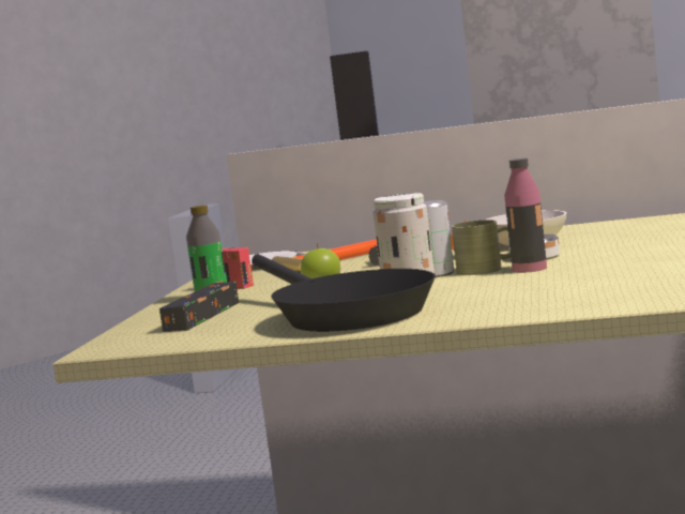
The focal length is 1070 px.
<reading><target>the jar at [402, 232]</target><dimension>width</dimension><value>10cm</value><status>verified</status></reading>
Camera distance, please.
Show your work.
Actual size = 10.0 cm (given)
Edge pixels: (375, 238), (429, 232)
Apparent size = √((429 - 375)² + (238 - 232)²) = 54 px
Depth = focal length · actual size / apparent size = 1070 · 10.0 / 54 = 198.1 cm
